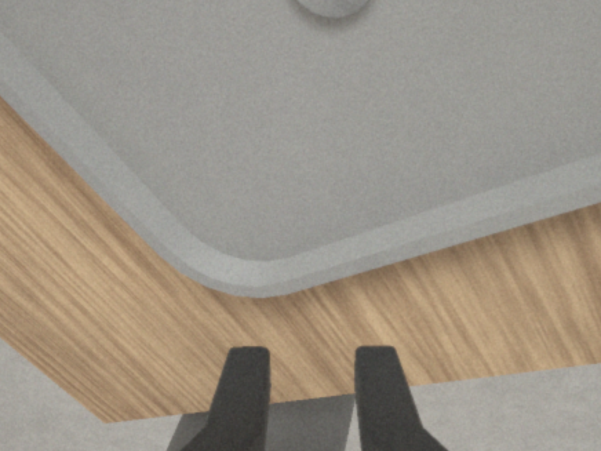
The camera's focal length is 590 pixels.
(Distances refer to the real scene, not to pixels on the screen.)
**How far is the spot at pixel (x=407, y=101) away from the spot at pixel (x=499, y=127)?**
About 2.2 centimetres.

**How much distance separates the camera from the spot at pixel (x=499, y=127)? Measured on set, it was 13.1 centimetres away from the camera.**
13.1 centimetres.

